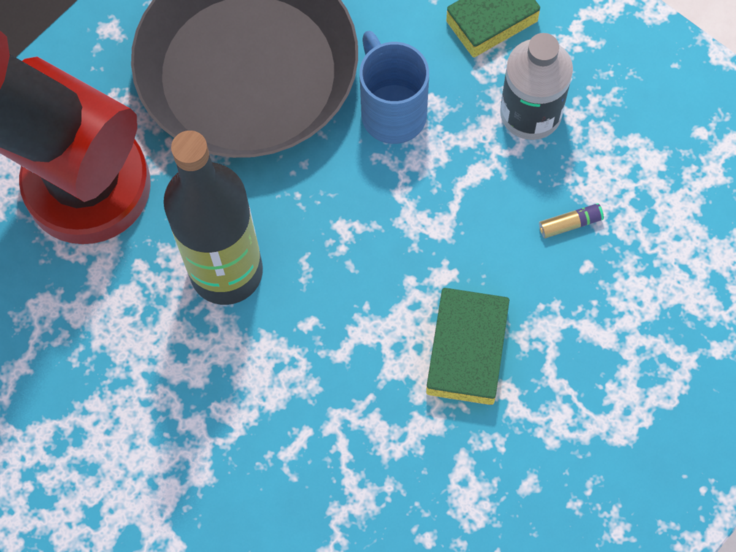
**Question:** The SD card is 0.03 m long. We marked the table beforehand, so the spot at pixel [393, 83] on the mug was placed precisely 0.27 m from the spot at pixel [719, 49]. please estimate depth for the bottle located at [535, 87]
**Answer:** 1.13 m

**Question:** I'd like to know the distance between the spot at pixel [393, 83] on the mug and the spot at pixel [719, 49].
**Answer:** 0.27 m

